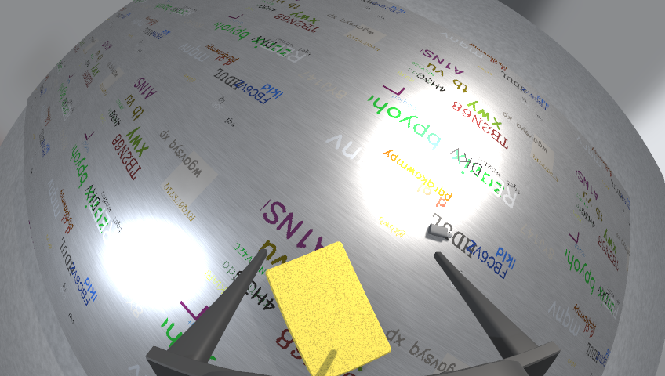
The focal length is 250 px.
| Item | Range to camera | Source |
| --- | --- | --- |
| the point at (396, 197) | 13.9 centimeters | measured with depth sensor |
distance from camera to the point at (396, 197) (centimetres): 13.9
